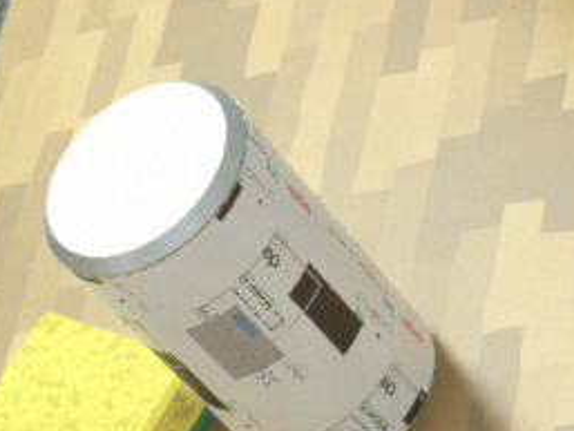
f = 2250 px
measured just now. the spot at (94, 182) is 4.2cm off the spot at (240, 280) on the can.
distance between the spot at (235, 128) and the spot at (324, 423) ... 8.3cm
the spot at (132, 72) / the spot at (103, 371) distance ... 13.6cm
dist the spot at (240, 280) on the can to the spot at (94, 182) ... 4.2cm
